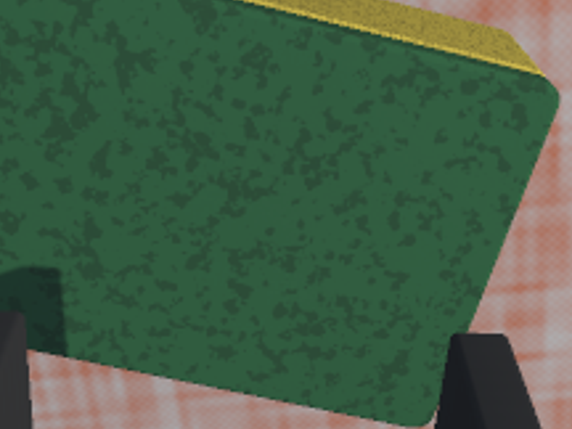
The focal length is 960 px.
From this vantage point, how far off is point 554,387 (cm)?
Point 554,387 sits about 22.3cm away.
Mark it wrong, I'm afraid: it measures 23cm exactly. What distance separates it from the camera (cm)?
I'll go with the given 23cm.
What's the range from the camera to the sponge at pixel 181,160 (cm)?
Depth: 16.3cm.
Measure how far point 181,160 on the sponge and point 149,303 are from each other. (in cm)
It comes to 2.9cm.
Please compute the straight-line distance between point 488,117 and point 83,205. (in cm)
I get 7.1cm.
